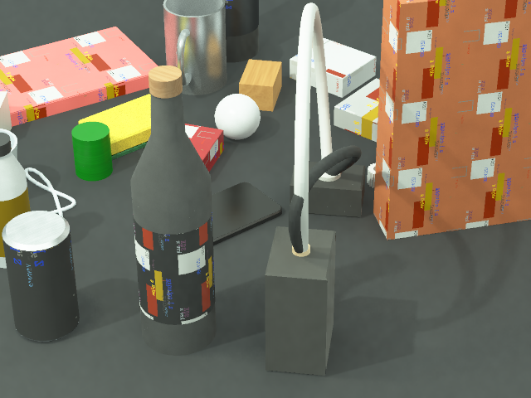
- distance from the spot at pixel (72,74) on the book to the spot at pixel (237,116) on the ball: 0.9 feet.
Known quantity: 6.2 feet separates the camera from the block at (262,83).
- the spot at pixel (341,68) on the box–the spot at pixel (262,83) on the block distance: 0.4 feet.
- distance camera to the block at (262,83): 6.2 feet.
